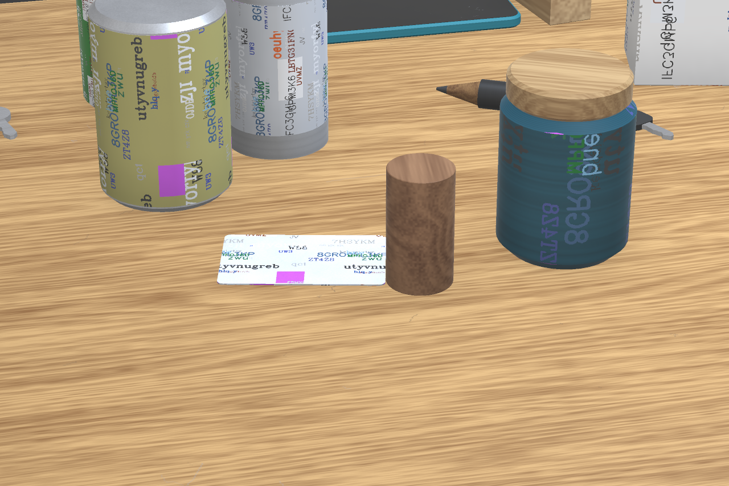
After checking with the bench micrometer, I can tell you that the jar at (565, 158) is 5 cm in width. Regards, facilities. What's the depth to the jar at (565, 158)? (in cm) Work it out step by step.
Actual size ≈ 5.0 cm, as given
Endpoints: (498, 156), (633, 161)
Size in pixels = √((633 - 498)² + (161 - 156)²) = 135 px
Focal length ≈ 1920 px
Depth = focal length × actual size / size in pixels = 1920 × 5.0 / 135 = 71.1 cm
